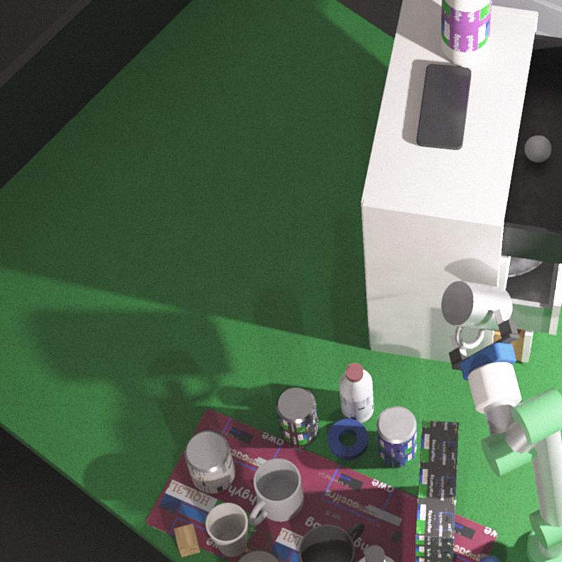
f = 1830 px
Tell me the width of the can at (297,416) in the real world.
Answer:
0.06 meters
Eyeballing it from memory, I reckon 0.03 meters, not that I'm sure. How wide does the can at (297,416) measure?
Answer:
0.06 meters
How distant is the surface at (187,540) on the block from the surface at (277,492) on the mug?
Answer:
0.18 meters
